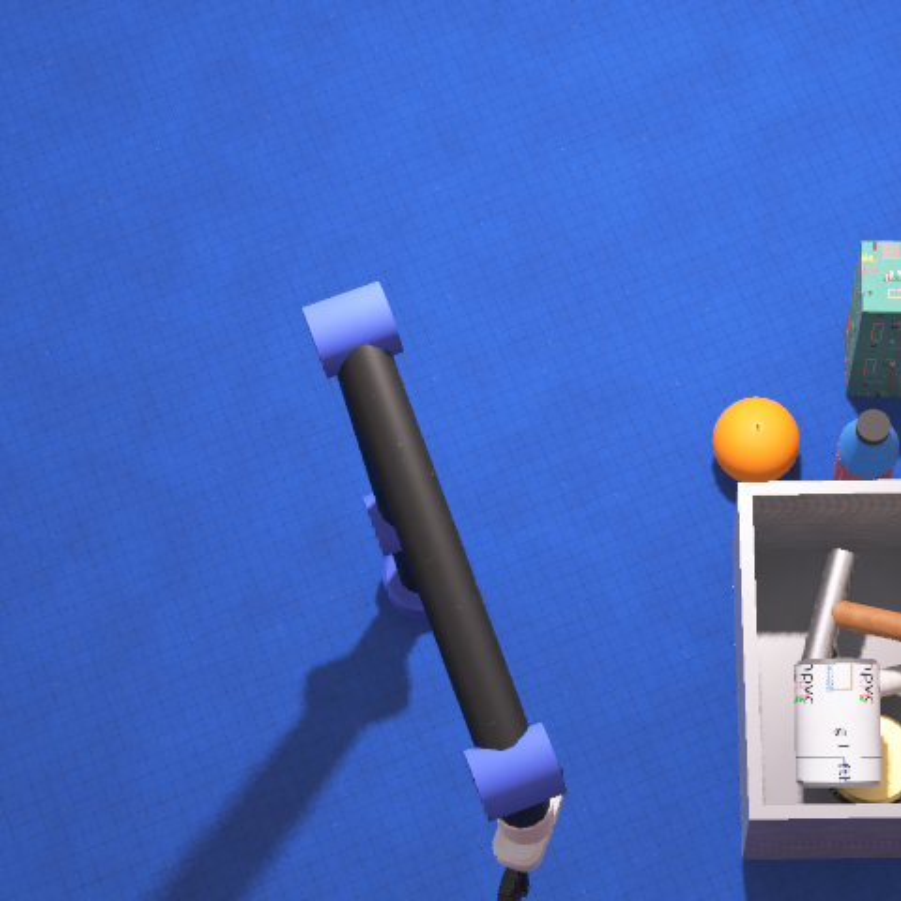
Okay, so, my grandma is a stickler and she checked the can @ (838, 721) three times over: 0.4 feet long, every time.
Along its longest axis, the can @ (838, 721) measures 0.4 feet.
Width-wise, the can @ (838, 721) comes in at 0.3 feet.
